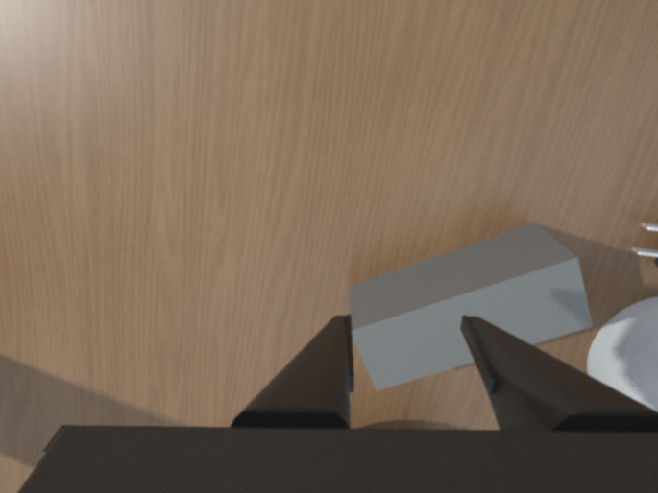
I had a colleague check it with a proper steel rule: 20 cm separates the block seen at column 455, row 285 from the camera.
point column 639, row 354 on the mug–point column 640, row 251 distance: 4.9 cm.
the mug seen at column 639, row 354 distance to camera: 21.7 cm.
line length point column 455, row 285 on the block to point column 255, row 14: 14.5 cm.
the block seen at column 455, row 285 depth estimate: 20 cm.
